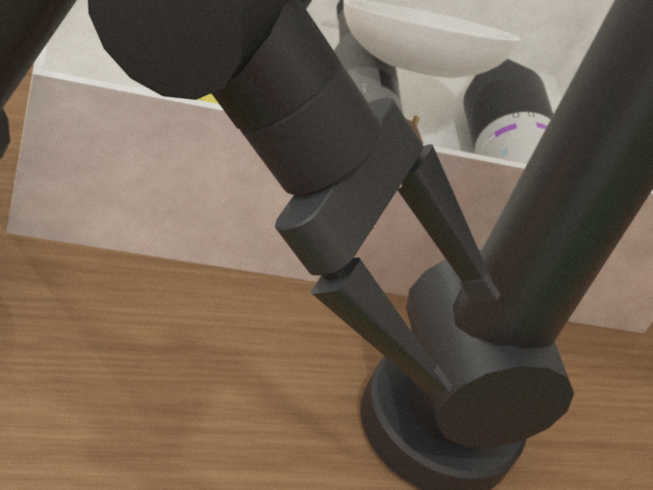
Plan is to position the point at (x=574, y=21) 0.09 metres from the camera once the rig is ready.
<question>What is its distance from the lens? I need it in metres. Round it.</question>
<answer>1.34</answer>
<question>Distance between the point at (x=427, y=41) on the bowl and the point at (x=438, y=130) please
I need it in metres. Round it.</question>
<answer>0.22</answer>
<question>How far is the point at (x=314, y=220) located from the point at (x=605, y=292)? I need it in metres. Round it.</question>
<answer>0.55</answer>
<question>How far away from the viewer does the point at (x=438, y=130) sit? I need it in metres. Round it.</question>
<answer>1.25</answer>
